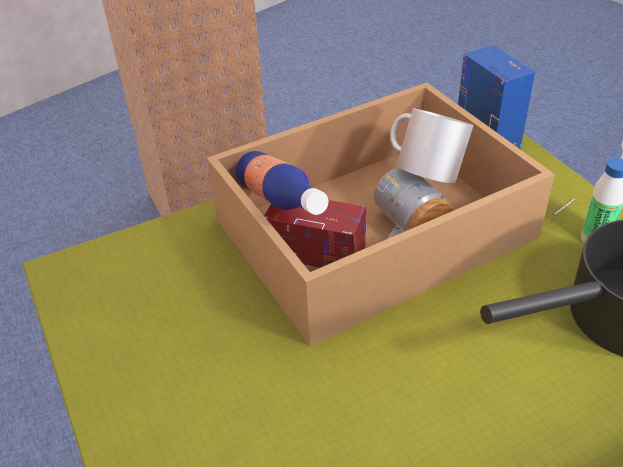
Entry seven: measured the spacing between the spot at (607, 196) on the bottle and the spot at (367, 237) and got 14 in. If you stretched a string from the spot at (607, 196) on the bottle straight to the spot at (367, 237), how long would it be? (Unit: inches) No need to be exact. 14 in
